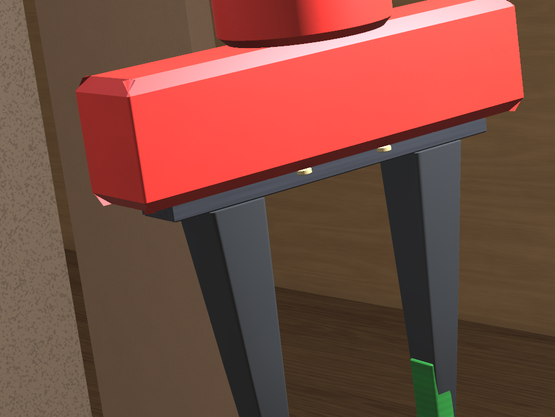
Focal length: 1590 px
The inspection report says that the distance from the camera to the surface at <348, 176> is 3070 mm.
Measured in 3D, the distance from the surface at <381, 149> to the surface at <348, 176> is 2649 mm.
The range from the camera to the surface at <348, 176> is 3070 mm.
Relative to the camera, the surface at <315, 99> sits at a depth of 407 mm.
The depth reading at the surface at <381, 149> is 424 mm.
